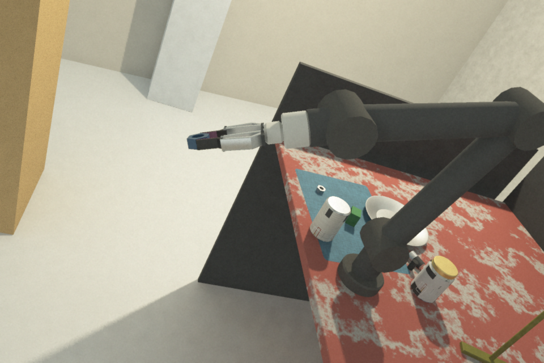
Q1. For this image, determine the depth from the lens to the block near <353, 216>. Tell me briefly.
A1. Depth: 1344 mm.

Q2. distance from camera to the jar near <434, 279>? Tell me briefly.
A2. Roughly 1174 mm from the viewpoint.

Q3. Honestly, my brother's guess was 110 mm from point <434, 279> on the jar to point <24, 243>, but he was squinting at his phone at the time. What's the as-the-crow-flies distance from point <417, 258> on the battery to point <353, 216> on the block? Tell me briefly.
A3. Around 222 mm.

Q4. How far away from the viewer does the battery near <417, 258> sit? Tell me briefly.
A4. About 1323 mm from the camera.

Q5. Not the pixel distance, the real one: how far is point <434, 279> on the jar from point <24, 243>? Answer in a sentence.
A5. That's roughly 1701 mm.

